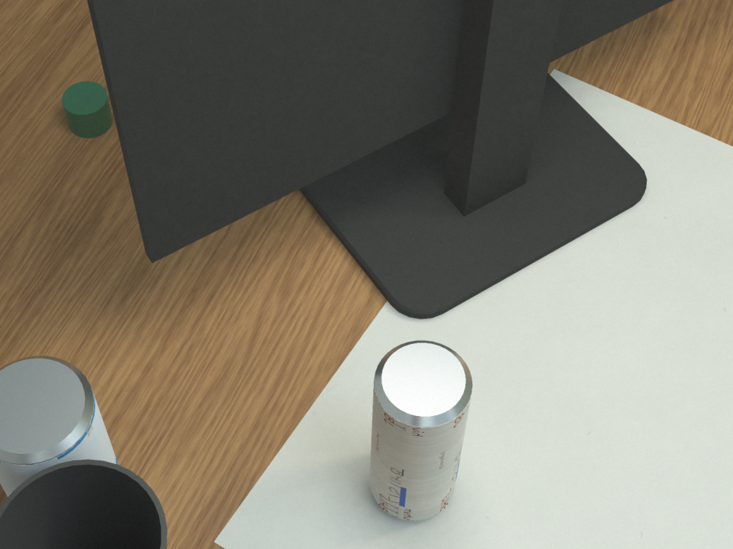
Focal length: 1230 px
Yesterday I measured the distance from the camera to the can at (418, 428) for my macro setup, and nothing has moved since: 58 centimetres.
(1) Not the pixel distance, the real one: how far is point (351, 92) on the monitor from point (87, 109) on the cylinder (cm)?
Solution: 23 centimetres
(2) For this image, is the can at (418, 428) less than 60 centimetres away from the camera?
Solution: Yep
